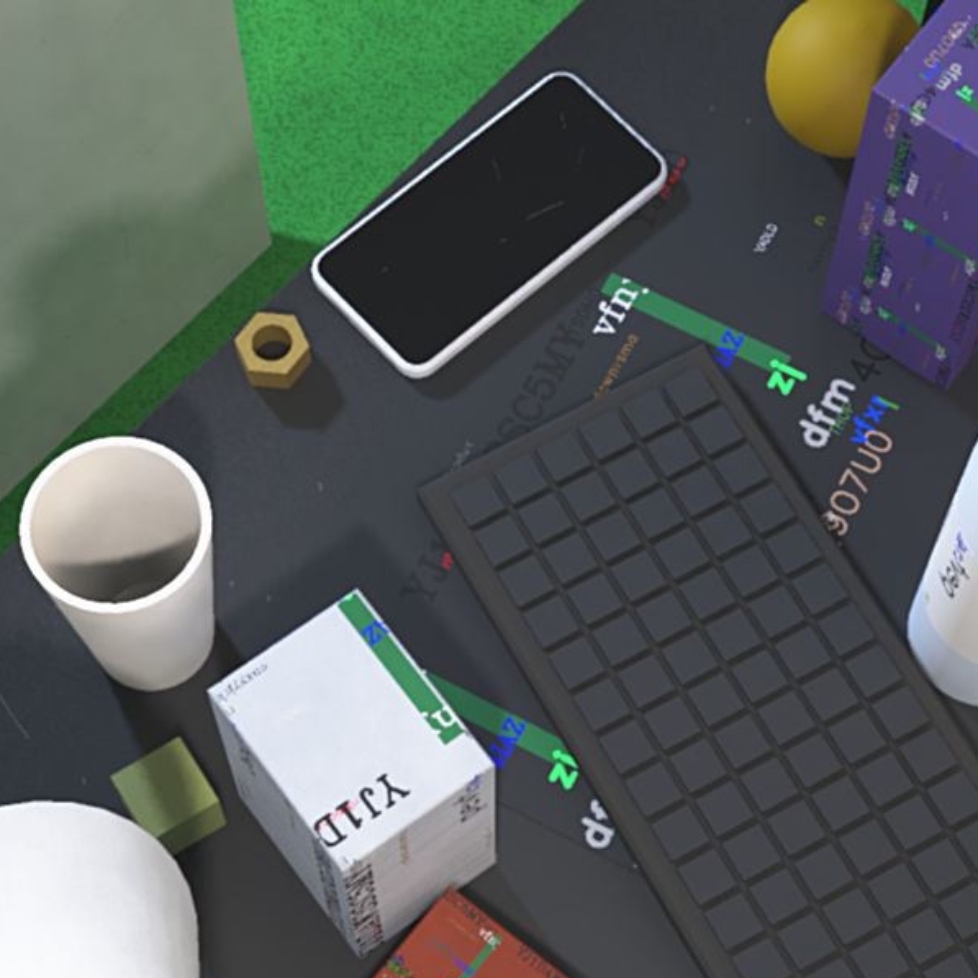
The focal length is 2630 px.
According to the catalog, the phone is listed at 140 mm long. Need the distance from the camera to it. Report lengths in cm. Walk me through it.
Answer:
Physical span ≈ 14.0 cm, as given
Opposite edges: (357, 328), (619, 118)
Span in pixels = √((619 - 357)² + (328 - 118)²) = 336 px
Depth = focal length · physical span / span in pixels = 2630 · 14.0 / 336 = 109.6 cm
